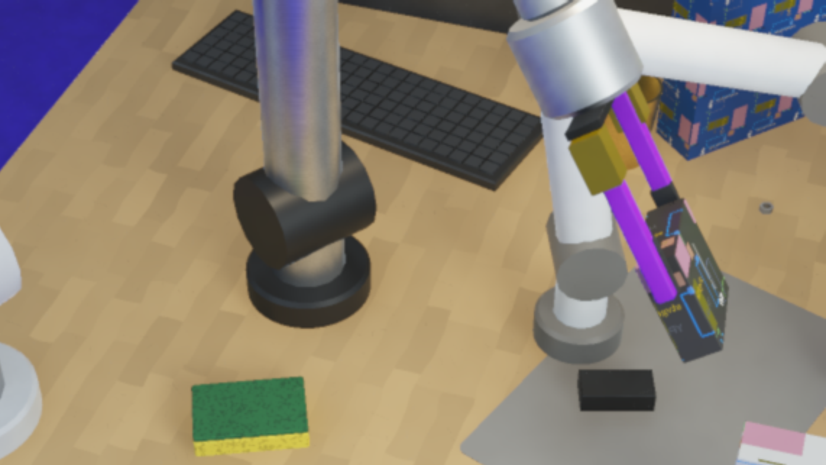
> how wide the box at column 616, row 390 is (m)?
0.04 m
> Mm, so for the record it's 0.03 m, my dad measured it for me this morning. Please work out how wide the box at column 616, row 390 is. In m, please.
0.03 m wide.
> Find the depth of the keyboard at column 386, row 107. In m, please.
The camera is 1.39 m from the keyboard at column 386, row 107.
